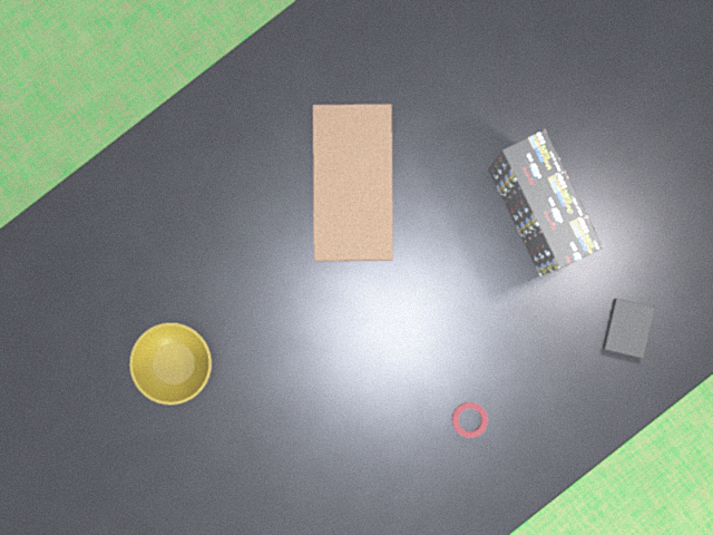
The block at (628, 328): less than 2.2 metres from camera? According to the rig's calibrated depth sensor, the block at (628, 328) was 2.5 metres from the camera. No
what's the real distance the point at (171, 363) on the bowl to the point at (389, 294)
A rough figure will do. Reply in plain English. Straight line: 0.4 metres.
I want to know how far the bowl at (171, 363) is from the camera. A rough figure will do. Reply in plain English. 2.5 metres from the camera.
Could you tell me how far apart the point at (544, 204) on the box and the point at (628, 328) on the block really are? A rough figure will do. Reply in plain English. It comes to 0.3 metres.
